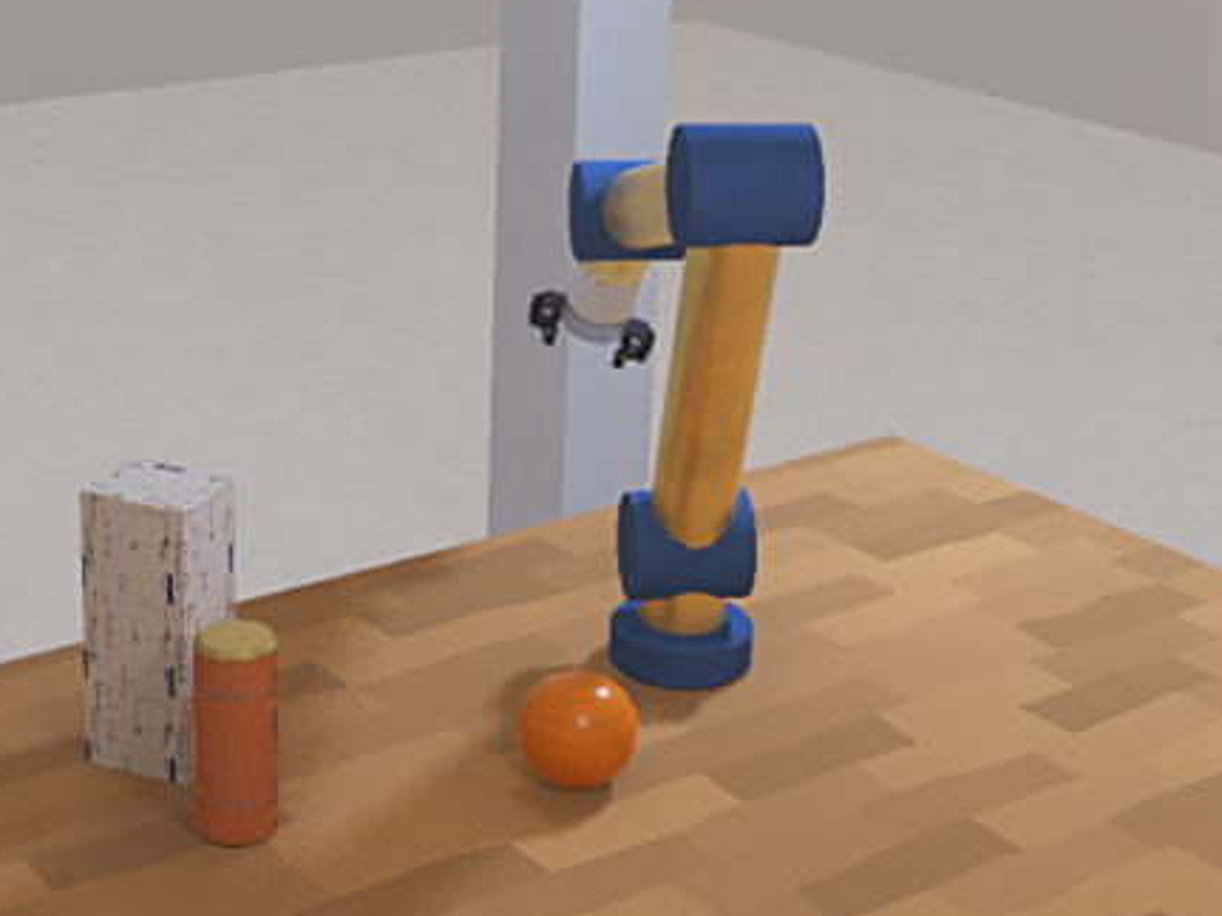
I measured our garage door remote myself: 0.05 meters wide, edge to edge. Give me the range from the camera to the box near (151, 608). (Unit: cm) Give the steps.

Real span ~ 8.7 cm
Edge pixels: (83, 622), (216, 622)
Apparent span = 216 - 83 = 133 px
Focal length ~ 2560 px
Depth = focal length * real span / apparent span = 2560 * 8.7 / 133 = 167.5 cm
